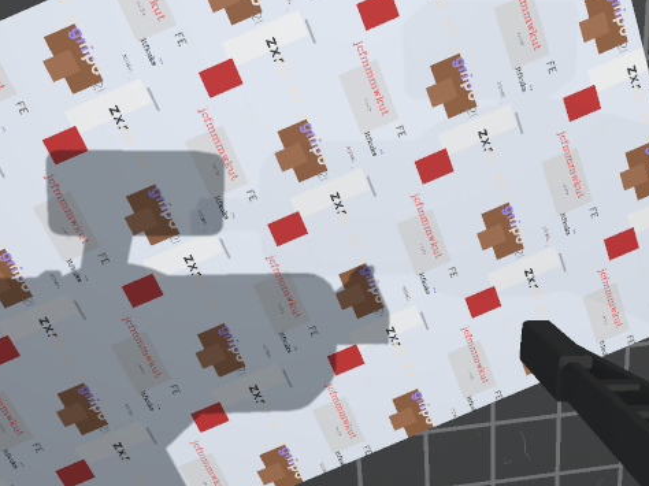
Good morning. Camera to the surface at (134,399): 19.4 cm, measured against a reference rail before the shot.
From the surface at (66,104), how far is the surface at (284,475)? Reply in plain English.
The direct distance between the surface at (66,104) and the surface at (284,475) works out to 15.2 cm.
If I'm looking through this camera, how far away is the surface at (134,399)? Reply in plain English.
The range from the camera to the surface at (134,399) is 19.4 cm.
